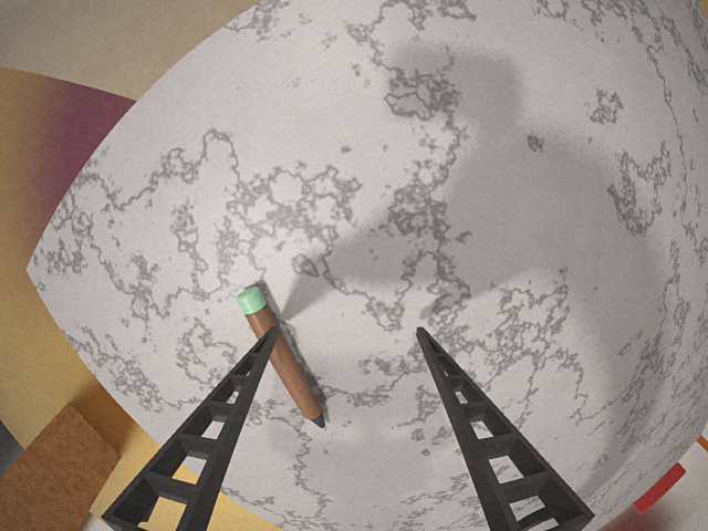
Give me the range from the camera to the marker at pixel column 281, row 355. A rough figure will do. 16 cm.
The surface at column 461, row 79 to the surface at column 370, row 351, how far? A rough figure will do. 16 cm.
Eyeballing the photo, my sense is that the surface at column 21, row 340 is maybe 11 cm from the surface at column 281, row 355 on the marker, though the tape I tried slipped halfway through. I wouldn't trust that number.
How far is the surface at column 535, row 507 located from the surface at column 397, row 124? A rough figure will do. 47 cm.
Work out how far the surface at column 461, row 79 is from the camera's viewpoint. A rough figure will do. 13 cm.
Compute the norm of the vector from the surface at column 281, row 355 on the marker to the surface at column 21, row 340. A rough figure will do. 237 cm.
